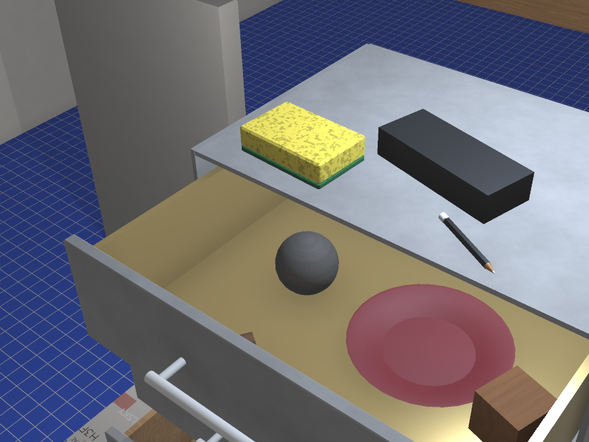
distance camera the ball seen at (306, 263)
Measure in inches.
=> approximately 30.8 inches
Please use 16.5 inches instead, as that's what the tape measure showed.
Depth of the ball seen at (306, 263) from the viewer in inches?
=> 16.5 inches
